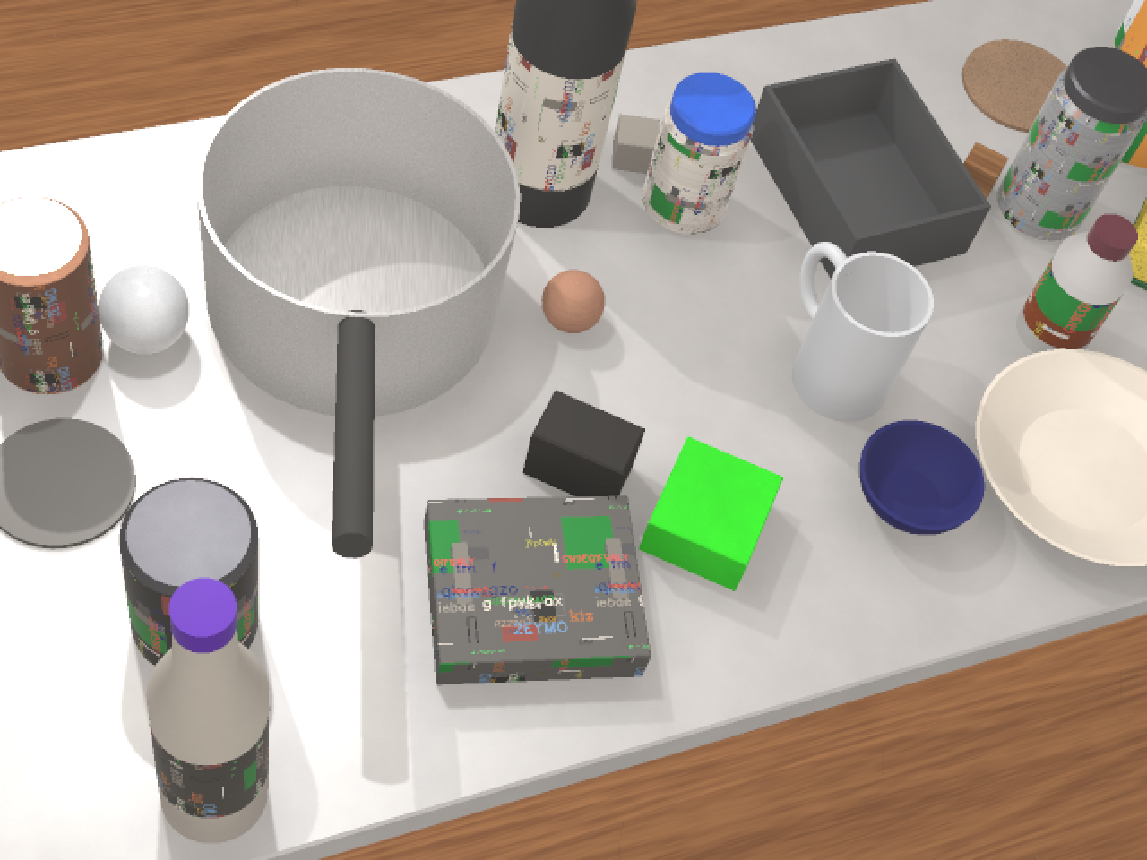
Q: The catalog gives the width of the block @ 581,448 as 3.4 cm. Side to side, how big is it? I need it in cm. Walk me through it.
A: Real size = 3.4 cm, as given
Answer: 3.4 cm
